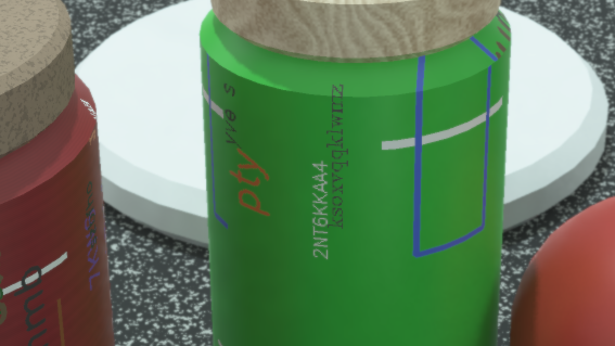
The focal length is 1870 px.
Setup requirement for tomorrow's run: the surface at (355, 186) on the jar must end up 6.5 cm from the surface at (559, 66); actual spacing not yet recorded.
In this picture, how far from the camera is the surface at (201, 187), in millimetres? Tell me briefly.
The depth is 502 mm.
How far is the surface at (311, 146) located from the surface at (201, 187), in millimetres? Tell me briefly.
Around 139 mm, point to point.
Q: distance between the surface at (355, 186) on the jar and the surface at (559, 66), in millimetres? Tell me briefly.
I'd say 212 mm.
